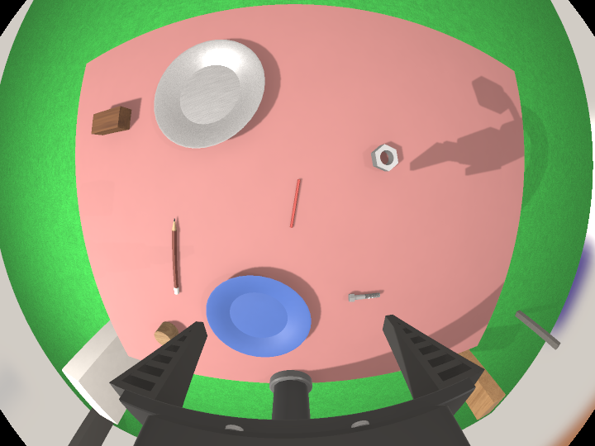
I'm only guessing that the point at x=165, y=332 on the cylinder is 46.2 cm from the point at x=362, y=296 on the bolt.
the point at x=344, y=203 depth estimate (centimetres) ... 29.5
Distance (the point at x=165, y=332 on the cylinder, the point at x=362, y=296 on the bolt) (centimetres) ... 35.3
